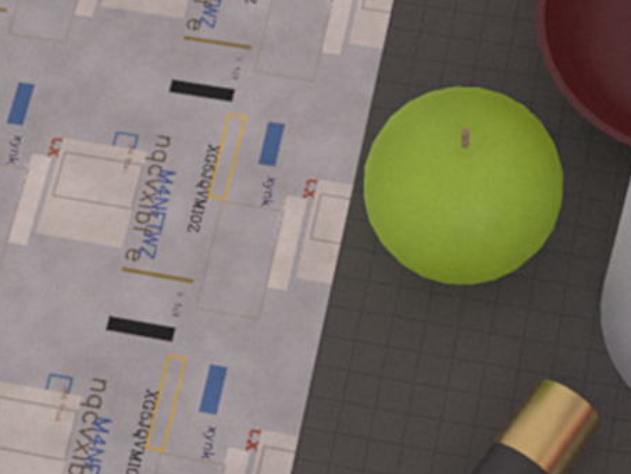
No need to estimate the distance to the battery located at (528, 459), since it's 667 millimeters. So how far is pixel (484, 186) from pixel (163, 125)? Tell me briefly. Straight line: 1284 millimeters.
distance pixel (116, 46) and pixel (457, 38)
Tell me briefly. Straight line: 1237 millimeters.
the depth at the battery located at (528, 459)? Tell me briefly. It's 667 millimeters away.
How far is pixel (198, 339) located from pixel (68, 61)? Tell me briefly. Straight line: 361 millimeters.
